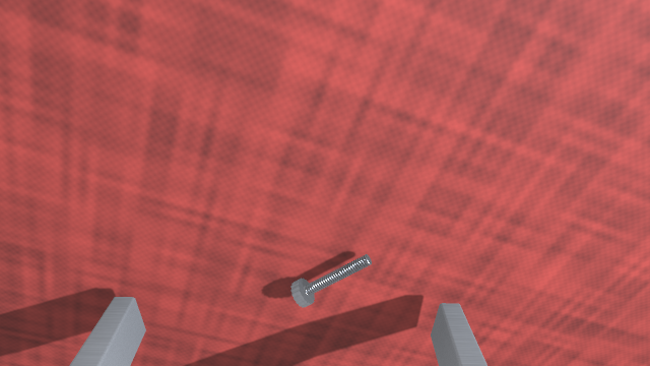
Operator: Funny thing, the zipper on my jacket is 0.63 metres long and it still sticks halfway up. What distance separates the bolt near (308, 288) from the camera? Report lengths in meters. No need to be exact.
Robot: Roughly 0.13 metres.
